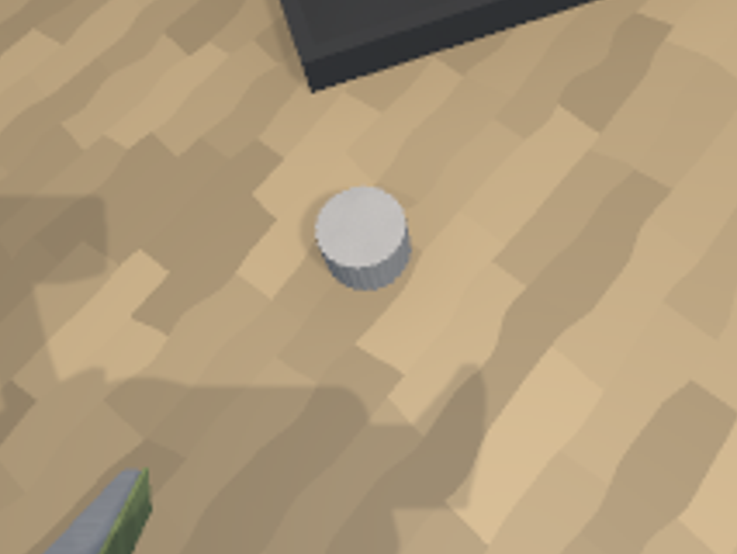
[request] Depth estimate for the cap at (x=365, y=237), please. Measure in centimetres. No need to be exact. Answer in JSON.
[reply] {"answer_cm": 28}
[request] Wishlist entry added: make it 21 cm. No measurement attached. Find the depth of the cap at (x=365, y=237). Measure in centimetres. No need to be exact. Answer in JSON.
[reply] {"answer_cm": 28}
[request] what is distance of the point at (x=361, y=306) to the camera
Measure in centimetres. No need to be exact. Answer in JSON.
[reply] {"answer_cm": 29}
